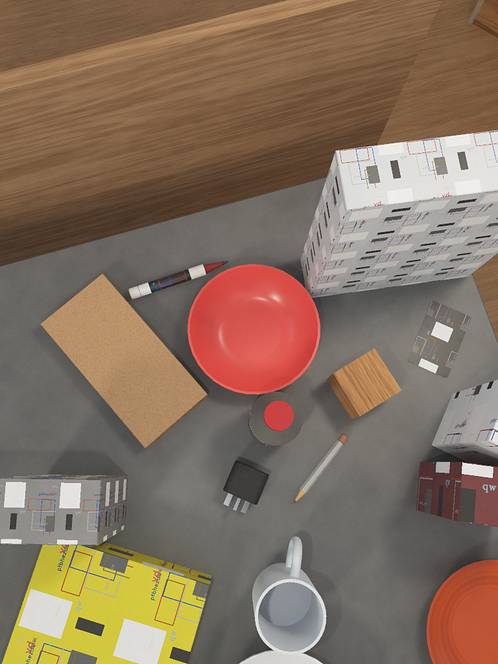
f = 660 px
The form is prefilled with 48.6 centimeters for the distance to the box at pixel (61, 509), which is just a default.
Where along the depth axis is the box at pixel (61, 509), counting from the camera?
about 62.7 centimeters
